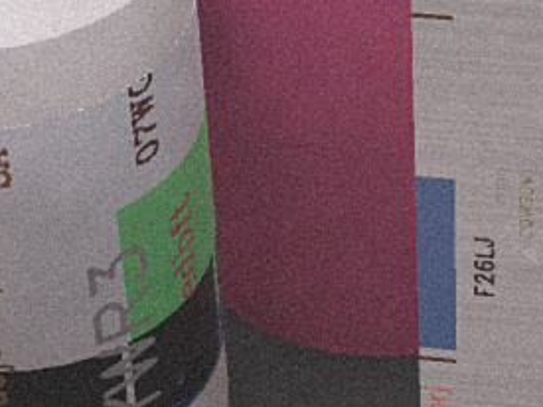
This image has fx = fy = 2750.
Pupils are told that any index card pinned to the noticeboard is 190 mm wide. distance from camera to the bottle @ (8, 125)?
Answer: approximately 404 mm
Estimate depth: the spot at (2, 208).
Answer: approximately 414 mm
